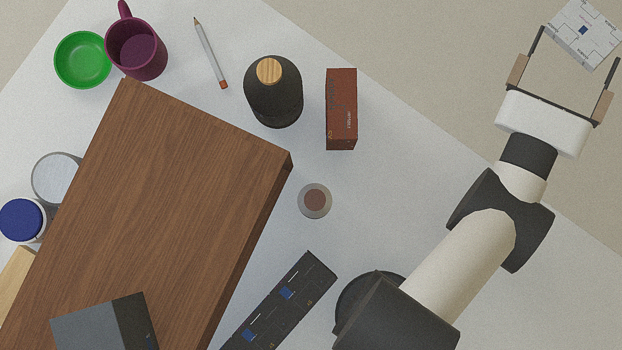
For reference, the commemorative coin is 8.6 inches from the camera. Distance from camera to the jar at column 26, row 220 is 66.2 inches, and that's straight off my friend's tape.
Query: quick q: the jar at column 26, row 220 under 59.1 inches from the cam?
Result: No
